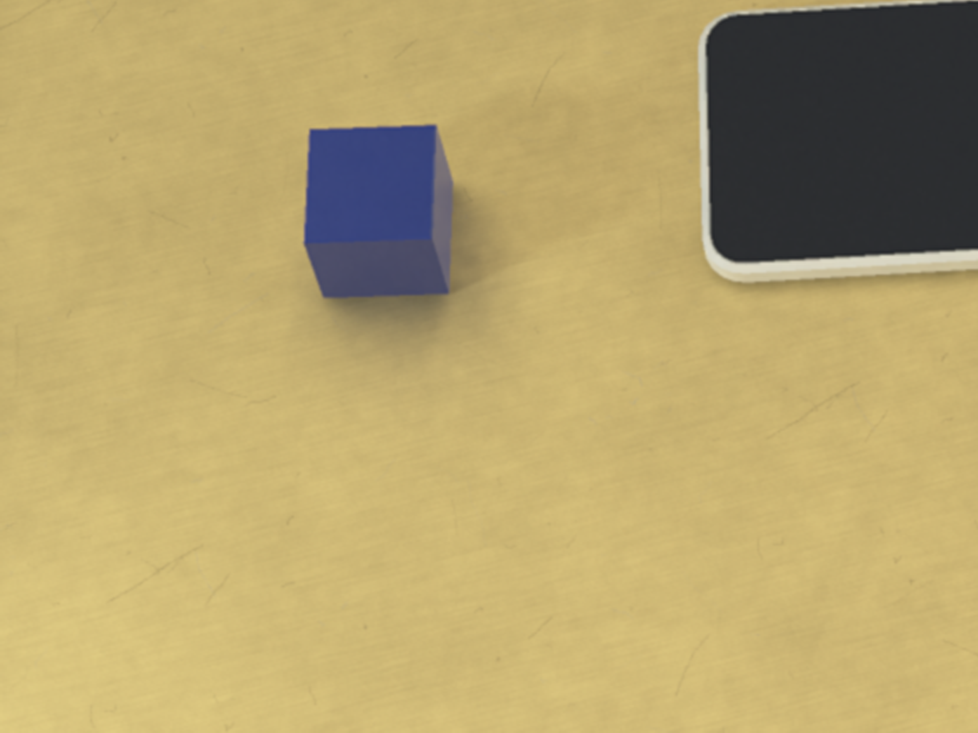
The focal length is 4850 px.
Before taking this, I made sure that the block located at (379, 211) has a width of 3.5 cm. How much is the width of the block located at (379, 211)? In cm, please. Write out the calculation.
Real span = 3.5 cm, as given
No estimate is needed, so the answer is 3.5 cm.
